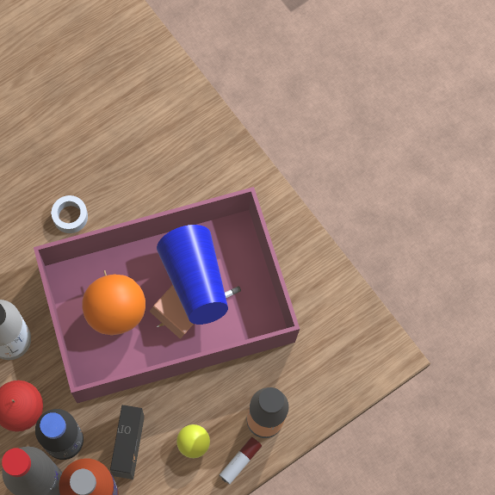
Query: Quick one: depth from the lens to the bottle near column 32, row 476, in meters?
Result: Approx. 1.32 meters
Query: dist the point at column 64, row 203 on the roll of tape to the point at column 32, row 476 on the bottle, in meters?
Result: Approx. 0.43 meters
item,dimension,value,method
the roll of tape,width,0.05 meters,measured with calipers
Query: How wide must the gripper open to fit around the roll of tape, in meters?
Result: 0.05 meters
